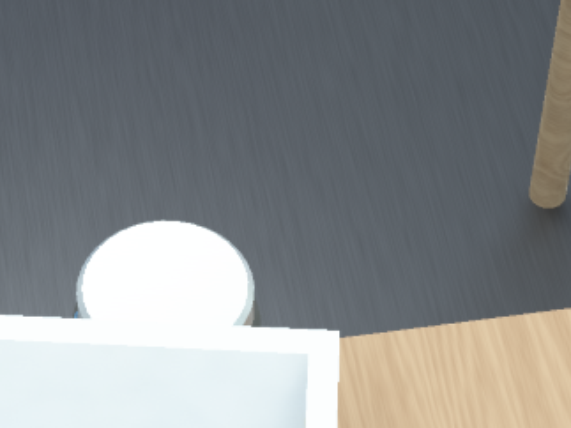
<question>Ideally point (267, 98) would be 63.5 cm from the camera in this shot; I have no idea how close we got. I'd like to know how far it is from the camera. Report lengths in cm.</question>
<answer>Close to 181.9 cm.</answer>
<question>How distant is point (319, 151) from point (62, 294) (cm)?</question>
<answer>Roughly 23.8 cm in a straight line.</answer>
